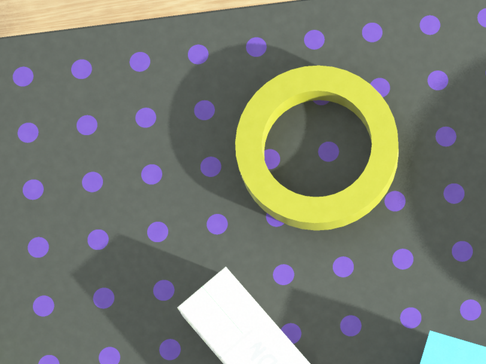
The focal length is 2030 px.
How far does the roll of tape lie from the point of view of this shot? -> roughly 1.41 m
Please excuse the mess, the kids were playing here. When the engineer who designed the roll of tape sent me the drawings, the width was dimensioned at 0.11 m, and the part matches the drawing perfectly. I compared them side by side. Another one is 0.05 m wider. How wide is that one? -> 0.16 m
